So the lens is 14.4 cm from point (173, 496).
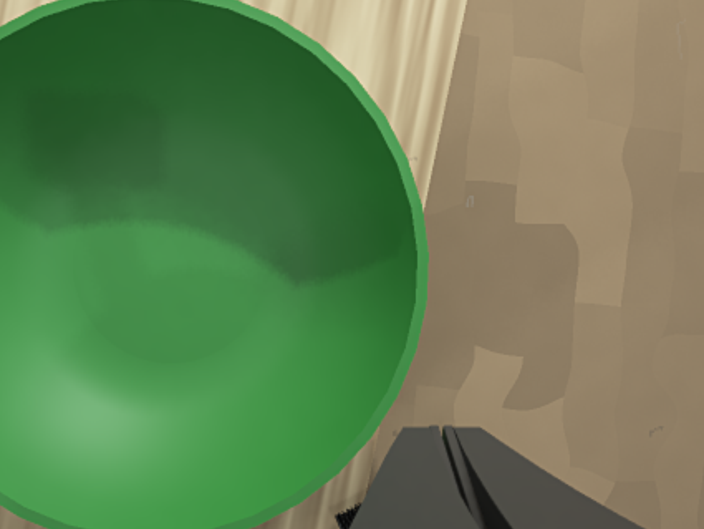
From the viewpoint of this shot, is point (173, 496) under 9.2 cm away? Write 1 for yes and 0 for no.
0
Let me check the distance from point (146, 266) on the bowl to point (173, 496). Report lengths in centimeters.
5.4 cm
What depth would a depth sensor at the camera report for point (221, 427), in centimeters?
That's 15.6 cm.
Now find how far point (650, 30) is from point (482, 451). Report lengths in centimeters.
14.1 cm
